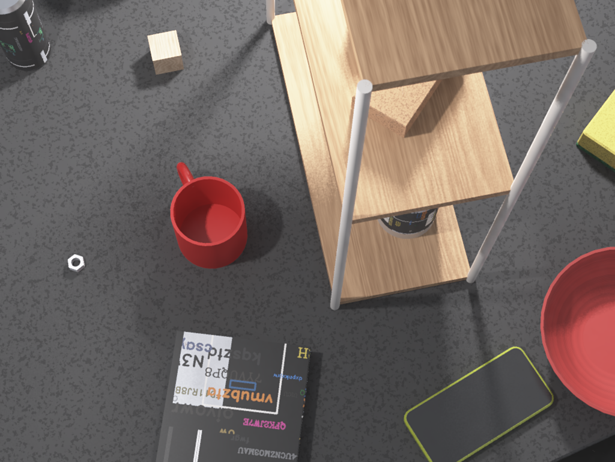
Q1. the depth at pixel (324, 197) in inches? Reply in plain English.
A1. 49 in or so.

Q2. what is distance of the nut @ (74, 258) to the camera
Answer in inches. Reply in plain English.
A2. Its depth is about 48 in.

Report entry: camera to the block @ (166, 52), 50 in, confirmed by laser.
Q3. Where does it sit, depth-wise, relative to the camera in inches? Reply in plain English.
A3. No need to estimate: it's 50 in.

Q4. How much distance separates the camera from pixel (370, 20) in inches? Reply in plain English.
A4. It's 29.1 in away.

